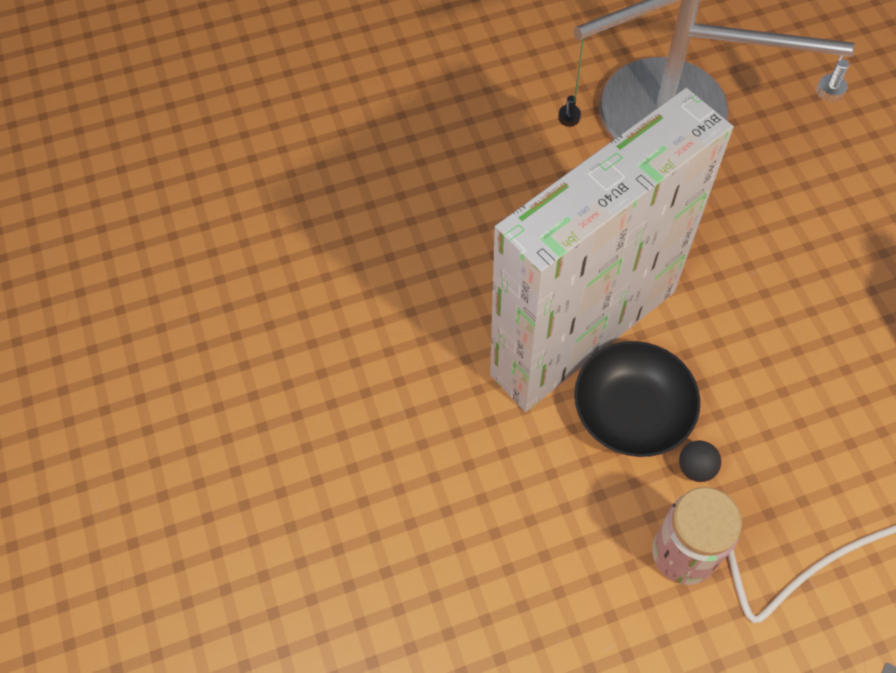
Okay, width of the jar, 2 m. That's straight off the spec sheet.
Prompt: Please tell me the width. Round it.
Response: It looks closer to 2 inches, so I'd double-check that 2 m.

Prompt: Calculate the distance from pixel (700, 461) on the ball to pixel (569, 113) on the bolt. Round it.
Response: 15 inches

